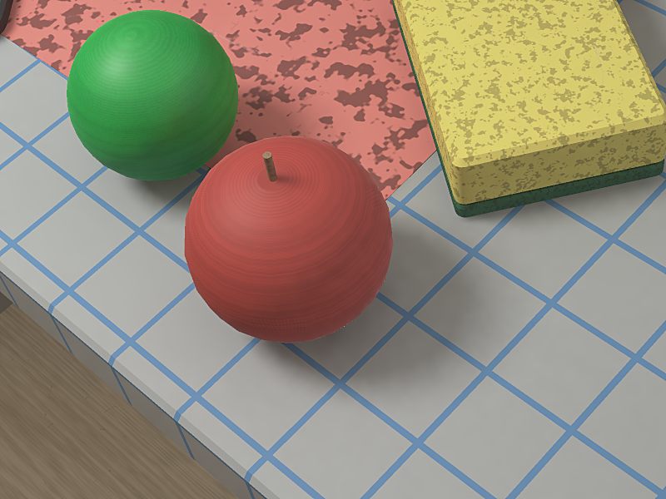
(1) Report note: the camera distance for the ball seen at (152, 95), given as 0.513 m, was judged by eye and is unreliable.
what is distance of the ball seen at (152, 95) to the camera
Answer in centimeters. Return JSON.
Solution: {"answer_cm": 39.6}
